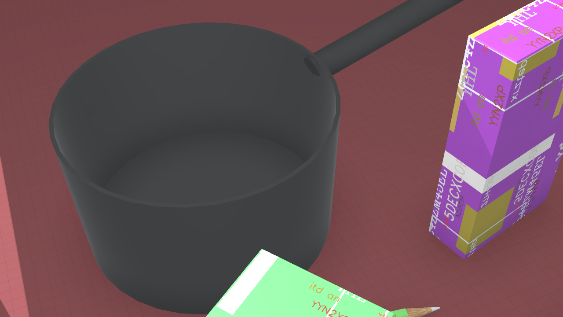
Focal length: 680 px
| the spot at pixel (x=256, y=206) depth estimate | 41.7 centimetres |
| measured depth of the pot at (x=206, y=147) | 60.4 centimetres |
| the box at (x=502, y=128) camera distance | 42.7 centimetres |
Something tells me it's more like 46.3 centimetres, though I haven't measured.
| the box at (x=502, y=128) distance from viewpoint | 42.7 centimetres |
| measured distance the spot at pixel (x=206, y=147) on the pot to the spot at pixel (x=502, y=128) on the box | 27.1 centimetres |
